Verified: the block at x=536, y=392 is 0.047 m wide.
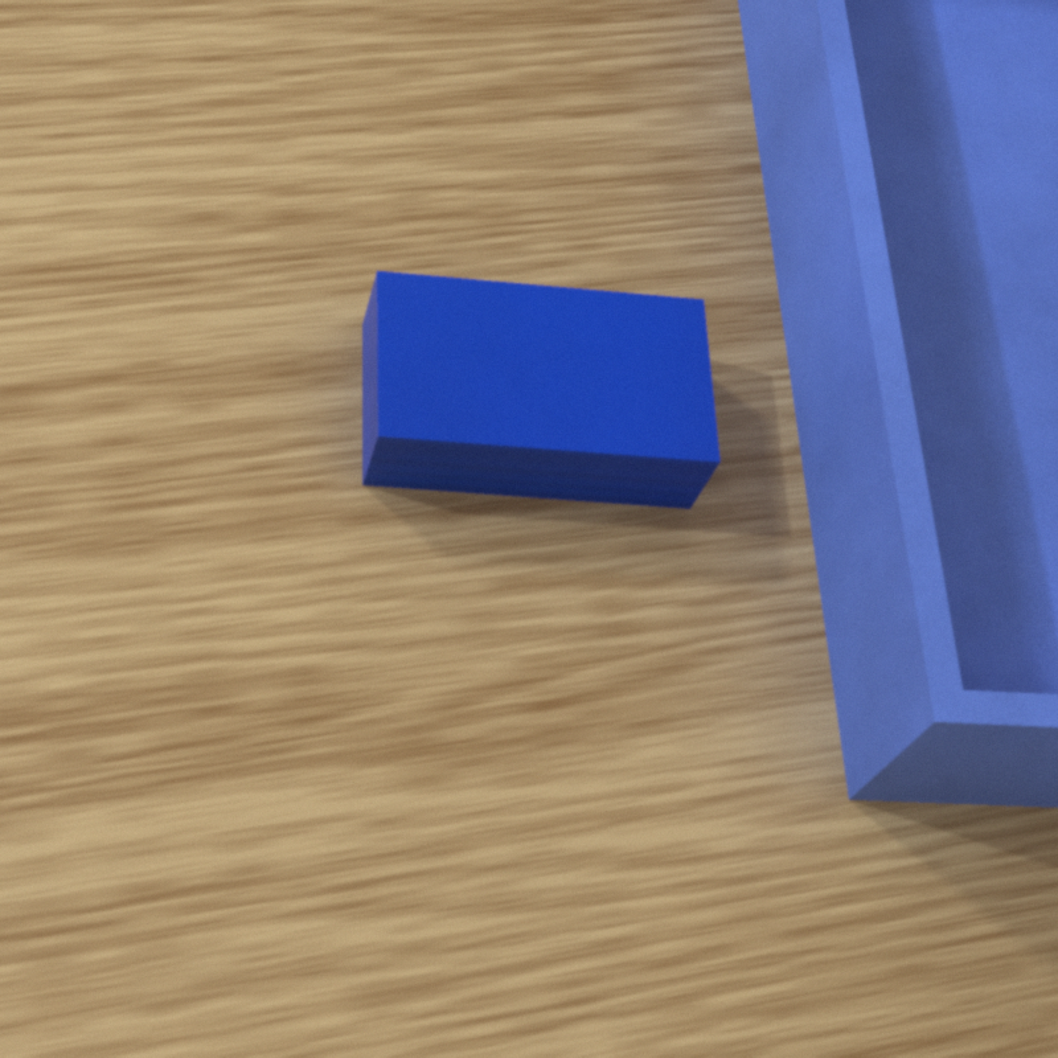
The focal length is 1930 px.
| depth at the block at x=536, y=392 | 0.417 m |
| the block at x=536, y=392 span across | 0.047 m |
